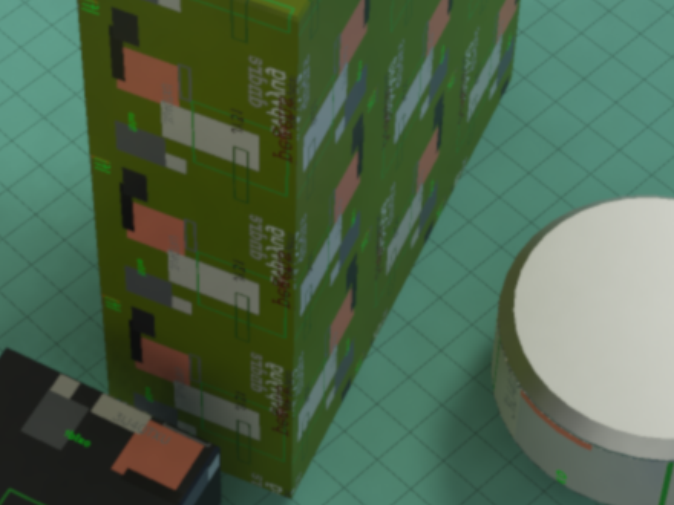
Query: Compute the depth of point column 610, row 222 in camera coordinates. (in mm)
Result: Around 762 millimeters.
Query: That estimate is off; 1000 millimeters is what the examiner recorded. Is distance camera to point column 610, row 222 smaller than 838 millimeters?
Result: No.
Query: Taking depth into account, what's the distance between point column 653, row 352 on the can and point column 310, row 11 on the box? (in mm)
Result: It comes to 244 millimeters.
